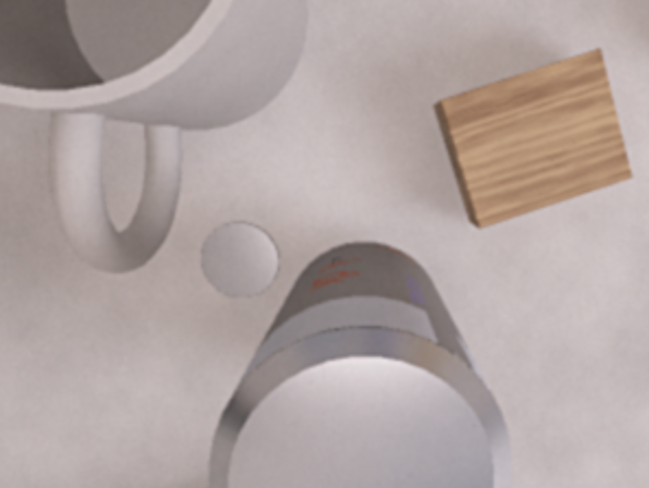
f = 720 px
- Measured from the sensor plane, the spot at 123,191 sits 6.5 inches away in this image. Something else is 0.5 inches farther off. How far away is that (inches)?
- 7 inches.
